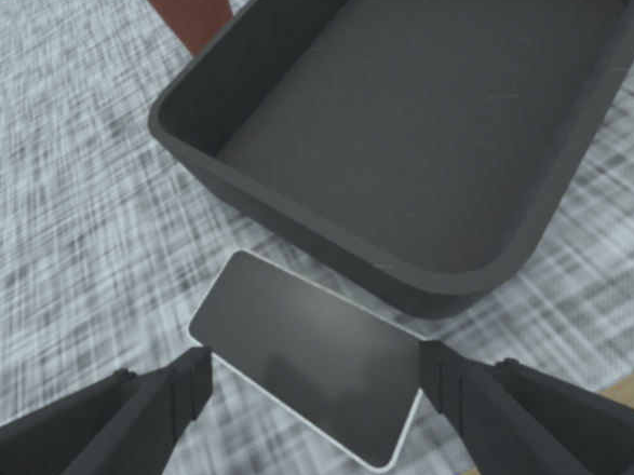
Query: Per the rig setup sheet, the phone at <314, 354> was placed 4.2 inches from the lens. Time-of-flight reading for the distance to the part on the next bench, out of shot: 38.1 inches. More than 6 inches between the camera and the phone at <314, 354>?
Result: no
